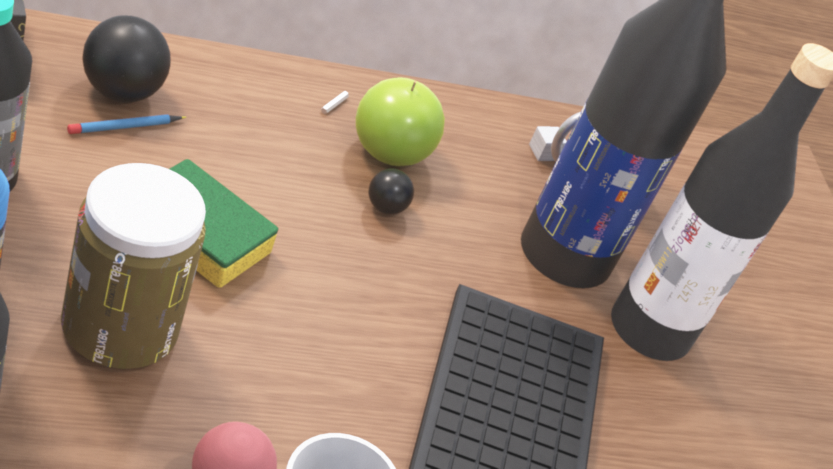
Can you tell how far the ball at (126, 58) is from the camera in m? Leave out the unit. 1.102
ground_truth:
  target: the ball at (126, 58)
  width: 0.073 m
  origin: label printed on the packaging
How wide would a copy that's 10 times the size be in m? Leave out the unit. 0.73
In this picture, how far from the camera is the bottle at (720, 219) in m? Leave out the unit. 1.017
